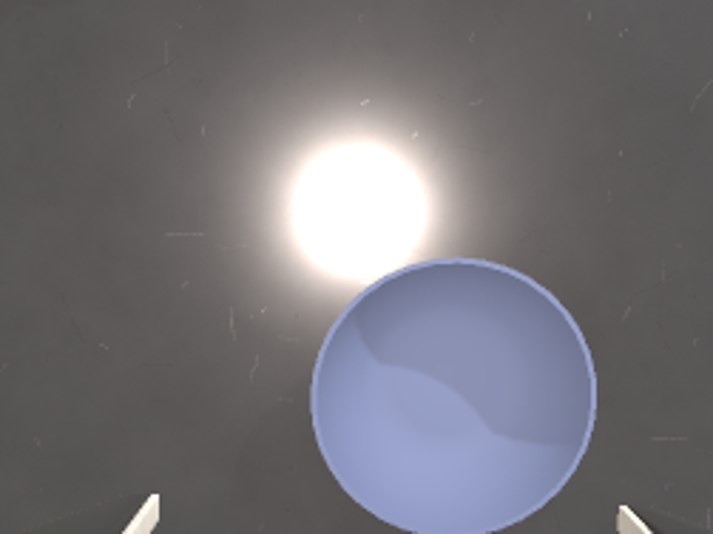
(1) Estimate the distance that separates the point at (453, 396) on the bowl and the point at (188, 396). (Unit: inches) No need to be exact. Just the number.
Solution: 6
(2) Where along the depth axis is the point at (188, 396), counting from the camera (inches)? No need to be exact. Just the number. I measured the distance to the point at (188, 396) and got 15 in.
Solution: 15
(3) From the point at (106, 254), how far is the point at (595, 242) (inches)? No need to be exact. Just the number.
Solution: 11
